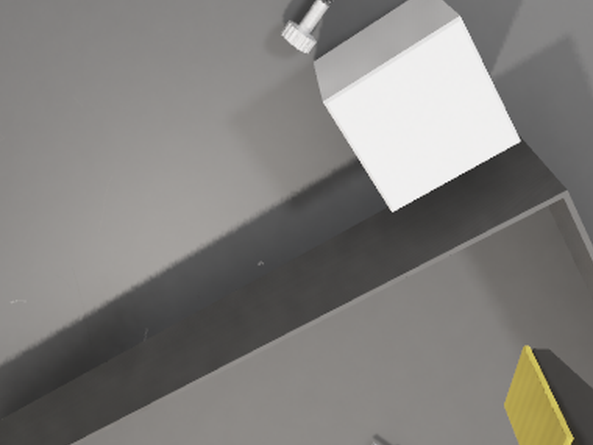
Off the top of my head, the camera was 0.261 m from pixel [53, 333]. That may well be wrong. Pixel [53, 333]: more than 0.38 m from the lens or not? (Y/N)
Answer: N.
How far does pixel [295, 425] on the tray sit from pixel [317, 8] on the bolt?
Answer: Approximately 0.2 m.
